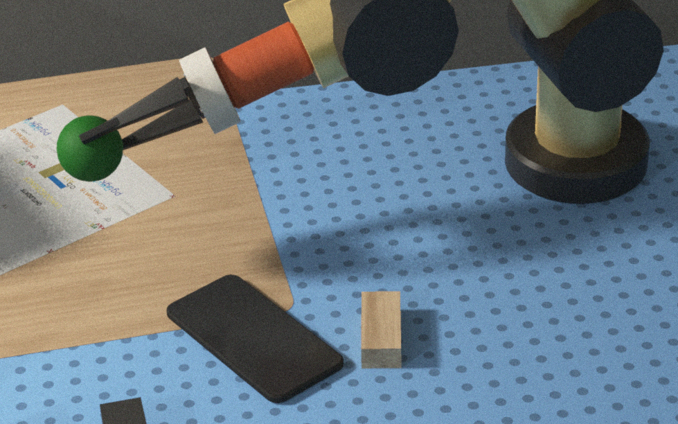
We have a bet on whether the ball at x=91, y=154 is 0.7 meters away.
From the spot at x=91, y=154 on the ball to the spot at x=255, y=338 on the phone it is 0.2 meters.
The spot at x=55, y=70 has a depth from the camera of 2.2 meters.
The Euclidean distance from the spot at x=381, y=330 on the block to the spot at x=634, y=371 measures 0.2 meters.
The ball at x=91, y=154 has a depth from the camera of 1.5 meters.
